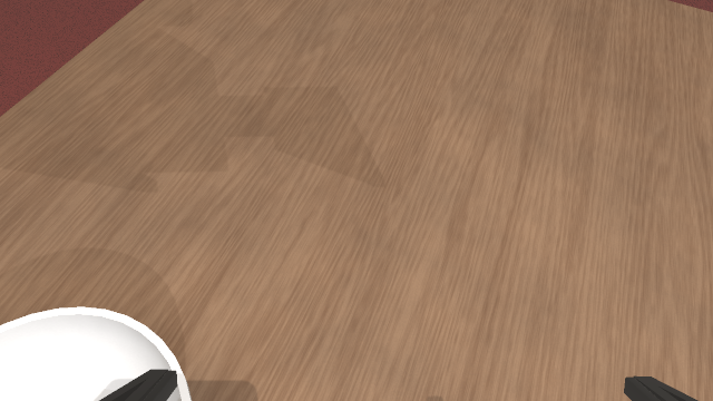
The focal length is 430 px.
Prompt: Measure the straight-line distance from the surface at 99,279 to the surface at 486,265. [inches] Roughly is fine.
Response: 8 inches

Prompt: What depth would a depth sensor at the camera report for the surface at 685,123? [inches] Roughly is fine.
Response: 12 inches

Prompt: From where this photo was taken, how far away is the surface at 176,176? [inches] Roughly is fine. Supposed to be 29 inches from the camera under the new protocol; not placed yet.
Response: 10 inches

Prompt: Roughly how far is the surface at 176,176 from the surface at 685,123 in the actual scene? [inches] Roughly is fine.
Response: 14 inches

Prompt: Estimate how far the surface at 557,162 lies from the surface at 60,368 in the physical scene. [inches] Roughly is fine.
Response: 12 inches

